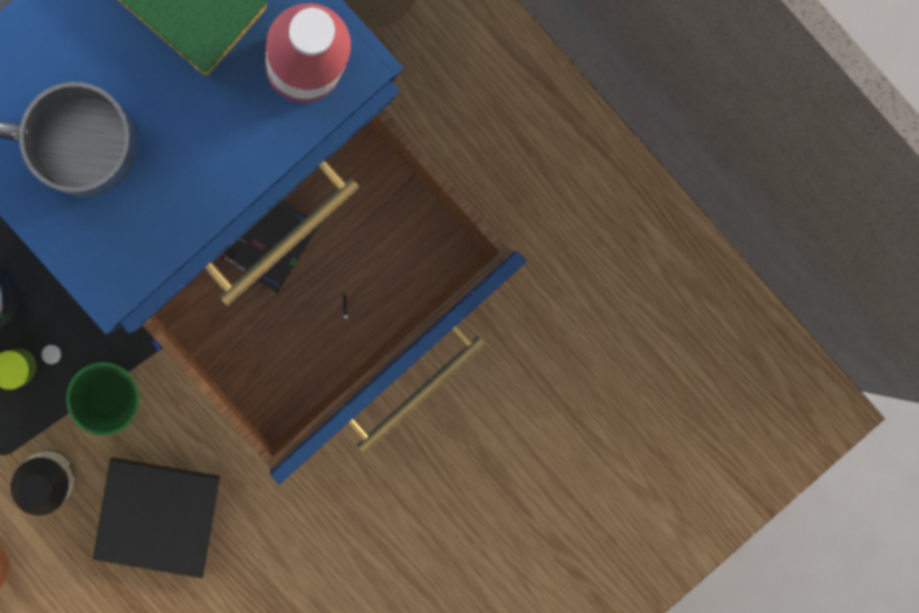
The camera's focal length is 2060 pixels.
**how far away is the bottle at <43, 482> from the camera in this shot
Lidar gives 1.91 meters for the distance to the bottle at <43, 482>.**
1.91 meters

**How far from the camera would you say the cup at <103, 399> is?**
about 2.04 meters

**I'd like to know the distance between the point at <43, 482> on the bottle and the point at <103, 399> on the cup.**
about 0.15 meters

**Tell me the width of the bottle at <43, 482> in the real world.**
about 0.05 meters

